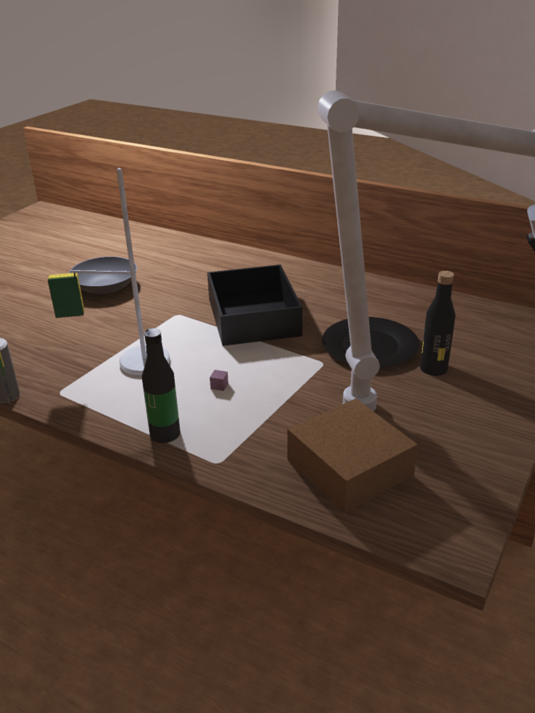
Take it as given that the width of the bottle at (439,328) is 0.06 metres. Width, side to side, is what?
0.06 metres.
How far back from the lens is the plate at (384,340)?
1.75 metres.
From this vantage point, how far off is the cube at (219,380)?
1.57 metres.
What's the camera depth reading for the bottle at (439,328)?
1.55 metres.
